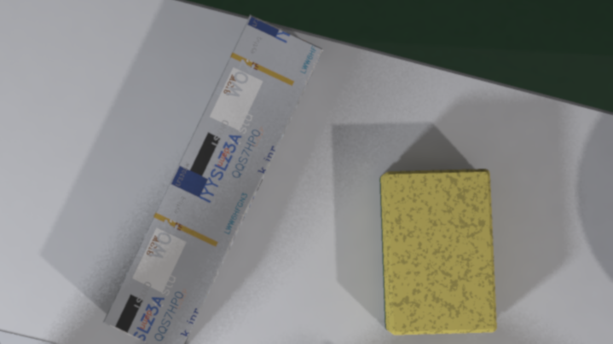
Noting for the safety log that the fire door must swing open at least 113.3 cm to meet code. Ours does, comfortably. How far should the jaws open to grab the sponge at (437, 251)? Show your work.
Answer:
Depth ≈ 68.2 cm
Opposite edges: (382, 254), (492, 250)
Apparent size = √((492 - 382)² + (254 - 250)²) = 110 px
Focal length ≈ 1200 px
Real size = depth · apparent size / focal length = 68.2 · 110 / 1200 = 6.3 cm
